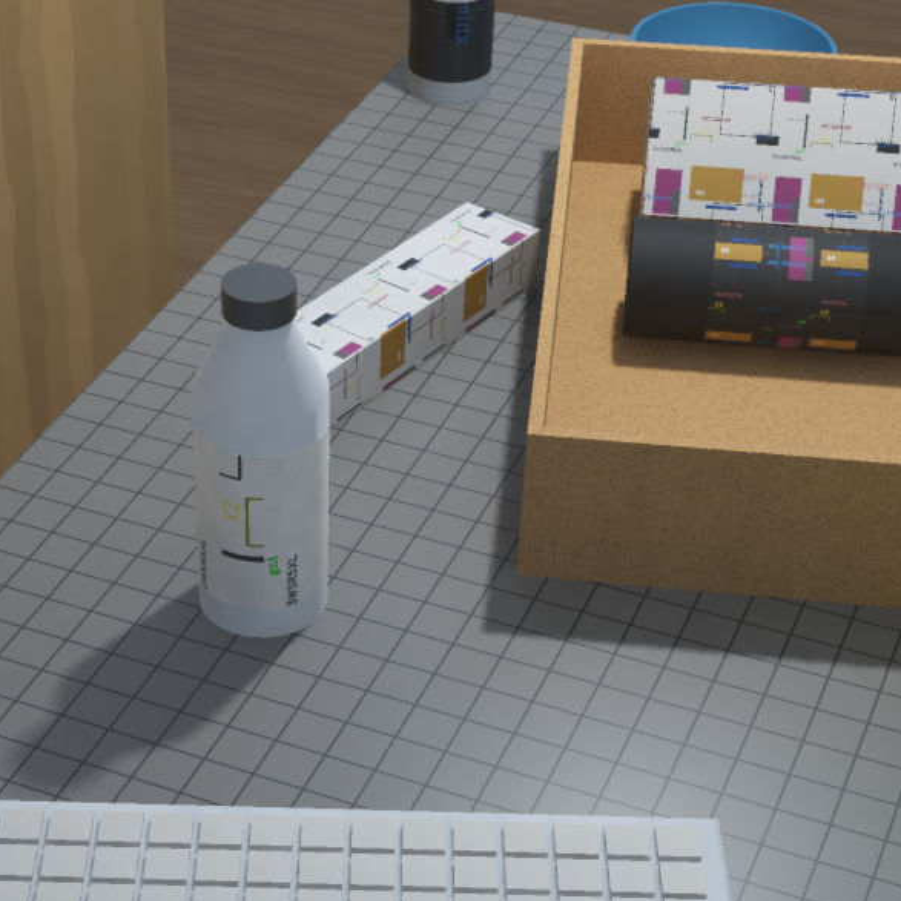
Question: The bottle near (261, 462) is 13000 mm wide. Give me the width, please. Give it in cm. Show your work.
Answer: 13000 mm can't be right, so I'll go by the picture.
Depth ≈ 88.2 cm
Edges: (194, 450), (327, 450)
Span in the image = 327 − 194 = 133 px
Focal length ≈ 2170 px
Real span = depth × span in the image / focal length = 88.2 × 133 / 2170 = 5.4 cm
